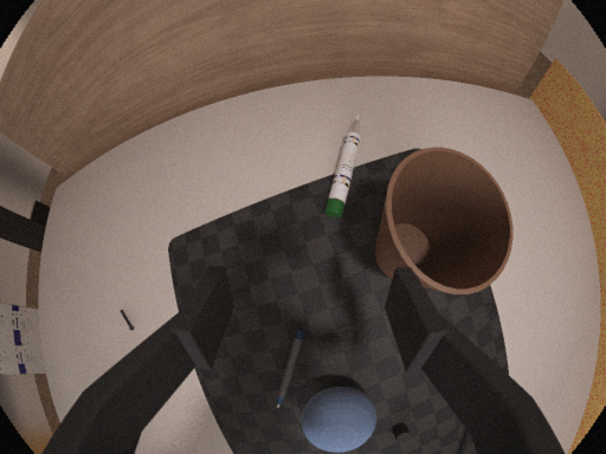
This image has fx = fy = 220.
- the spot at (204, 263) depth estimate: 23.5 centimeters.
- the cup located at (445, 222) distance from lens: 16.6 centimeters.
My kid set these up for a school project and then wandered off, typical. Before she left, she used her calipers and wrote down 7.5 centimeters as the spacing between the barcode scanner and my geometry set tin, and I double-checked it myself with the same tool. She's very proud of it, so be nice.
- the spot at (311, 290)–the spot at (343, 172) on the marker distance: 12.6 centimeters.
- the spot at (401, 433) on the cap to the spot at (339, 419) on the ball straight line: 9.4 centimeters.
